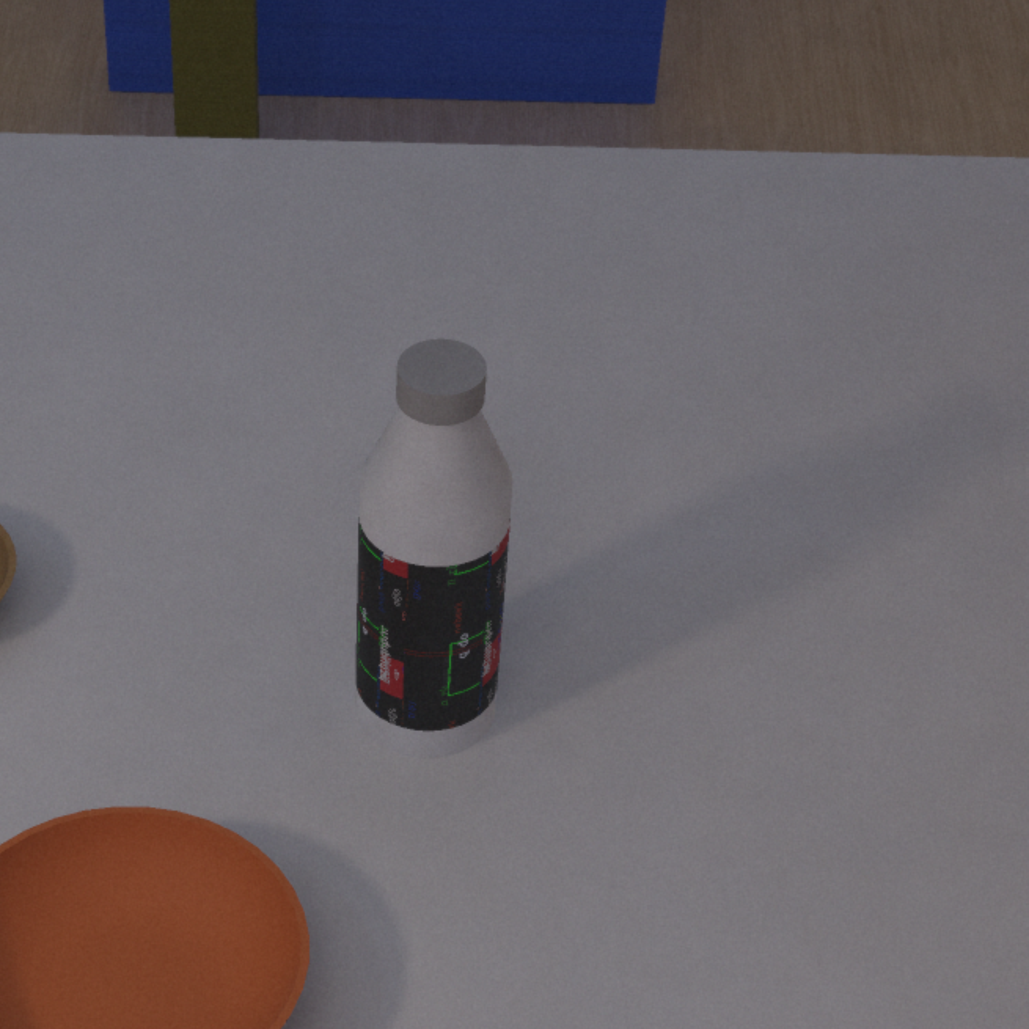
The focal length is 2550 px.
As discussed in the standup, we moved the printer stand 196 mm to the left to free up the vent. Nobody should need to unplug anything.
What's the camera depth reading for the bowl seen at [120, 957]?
889 mm
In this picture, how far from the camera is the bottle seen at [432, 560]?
882 mm
